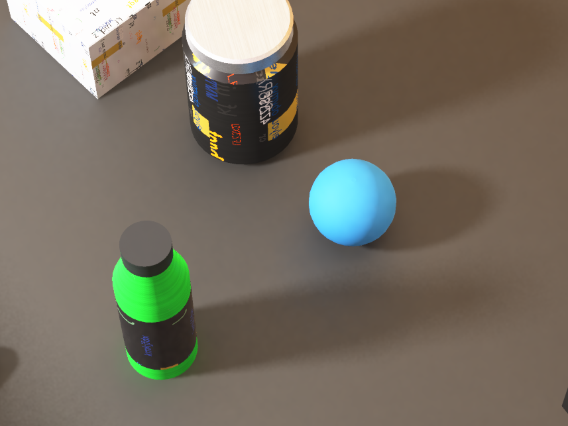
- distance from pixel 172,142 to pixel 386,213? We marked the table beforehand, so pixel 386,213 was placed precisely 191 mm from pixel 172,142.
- 191 mm
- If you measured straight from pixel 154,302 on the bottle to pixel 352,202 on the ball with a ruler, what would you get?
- 182 mm
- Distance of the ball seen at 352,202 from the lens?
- 1220 mm
